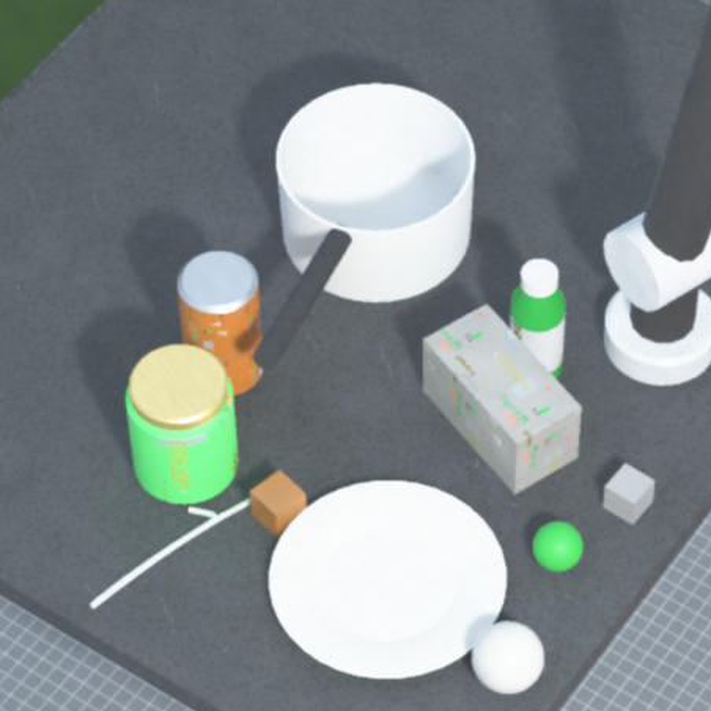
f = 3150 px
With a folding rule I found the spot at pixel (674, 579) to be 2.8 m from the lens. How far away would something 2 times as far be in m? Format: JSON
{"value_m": 5.6}
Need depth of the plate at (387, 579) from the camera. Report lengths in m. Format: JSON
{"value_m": 2}
